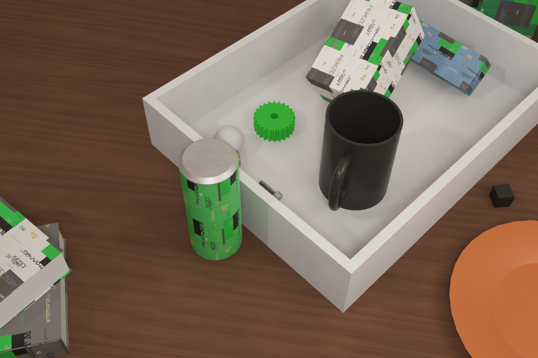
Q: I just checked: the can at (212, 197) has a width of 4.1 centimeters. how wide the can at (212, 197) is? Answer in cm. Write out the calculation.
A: Physical span = 4.1 cm (given)
Answer: 4.1 cm
